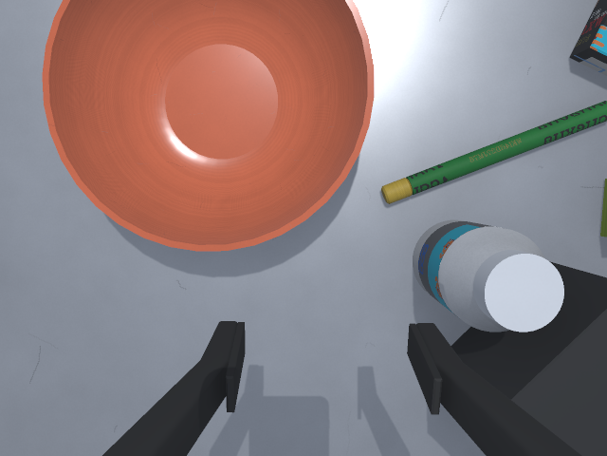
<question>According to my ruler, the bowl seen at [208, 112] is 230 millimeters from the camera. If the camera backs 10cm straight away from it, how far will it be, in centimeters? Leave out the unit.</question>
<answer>33</answer>
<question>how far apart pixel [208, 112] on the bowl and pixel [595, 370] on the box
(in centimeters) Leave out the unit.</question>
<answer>17.3</answer>
